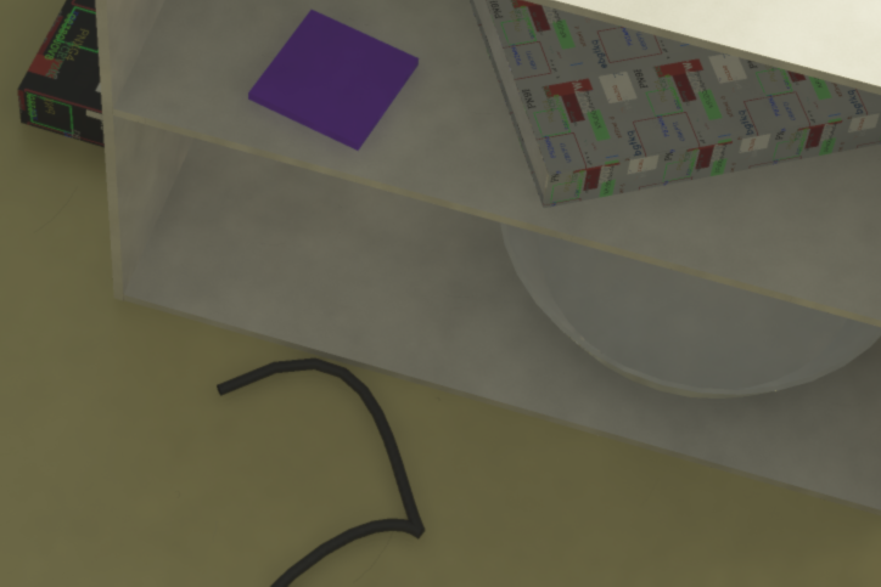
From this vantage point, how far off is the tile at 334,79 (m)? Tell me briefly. Roughly 1.28 metres from the viewpoint.
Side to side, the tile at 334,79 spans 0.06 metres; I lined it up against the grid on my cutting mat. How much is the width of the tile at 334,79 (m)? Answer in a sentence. It's 0.06 metres.
